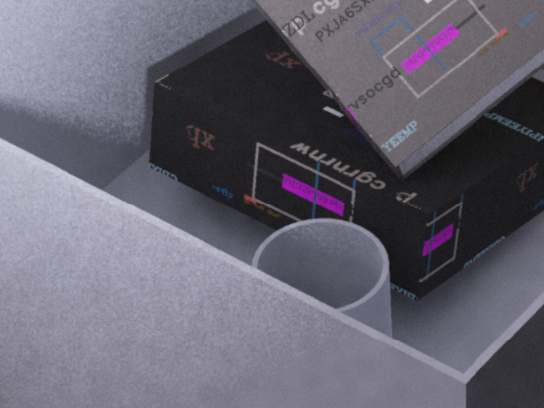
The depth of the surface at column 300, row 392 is 144 centimetres.
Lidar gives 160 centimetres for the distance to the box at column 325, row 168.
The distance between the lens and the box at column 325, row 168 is 160 centimetres.
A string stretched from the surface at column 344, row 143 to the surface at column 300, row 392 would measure 25 centimetres.
